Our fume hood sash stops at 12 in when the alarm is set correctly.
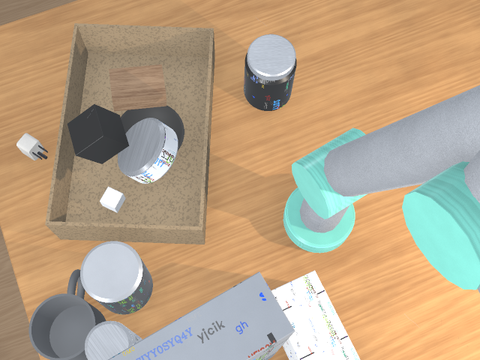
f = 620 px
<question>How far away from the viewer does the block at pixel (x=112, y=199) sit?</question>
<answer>33.3 in.</answer>
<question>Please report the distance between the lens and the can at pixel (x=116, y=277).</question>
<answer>It's 28.6 in away.</answer>
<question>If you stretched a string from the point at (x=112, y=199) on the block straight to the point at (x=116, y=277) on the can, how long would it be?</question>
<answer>Somewhere around 6 in.</answer>
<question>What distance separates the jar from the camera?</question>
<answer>It's 32.5 in away.</answer>
